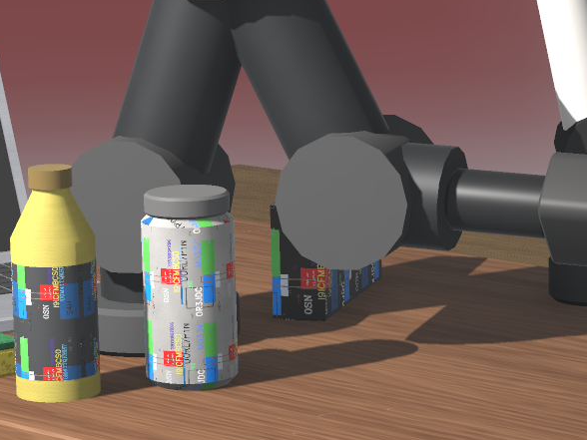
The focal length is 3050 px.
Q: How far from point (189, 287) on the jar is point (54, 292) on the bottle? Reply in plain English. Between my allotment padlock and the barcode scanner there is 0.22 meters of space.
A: Approximately 0.09 meters.
